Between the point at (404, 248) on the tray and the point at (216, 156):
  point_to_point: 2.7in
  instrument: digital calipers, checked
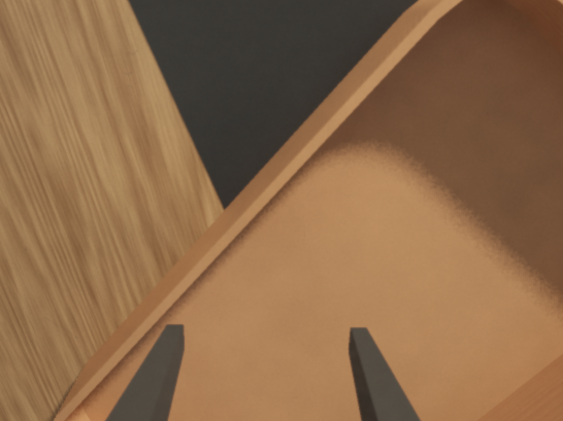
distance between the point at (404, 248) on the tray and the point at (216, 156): 2.7in
